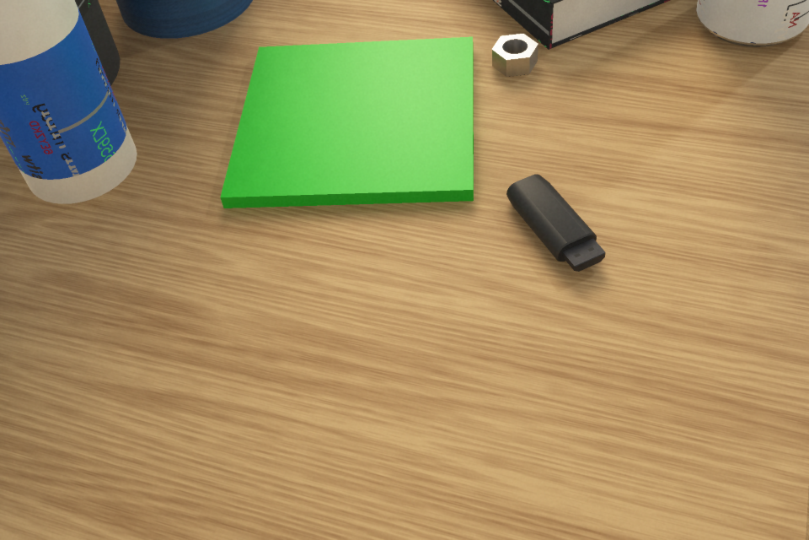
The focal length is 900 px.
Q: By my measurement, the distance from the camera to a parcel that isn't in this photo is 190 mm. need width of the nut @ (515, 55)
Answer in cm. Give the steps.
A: Distance from the camera ≈ 42.9 cm
Endpoints: (492, 55), (537, 55)
Span in pixels = 537 − 492 = 45 px
Actual span = distance from the camera × span in pixels ÷ focal length = 42.9 × 45 ÷ 900 = 2.1 cm
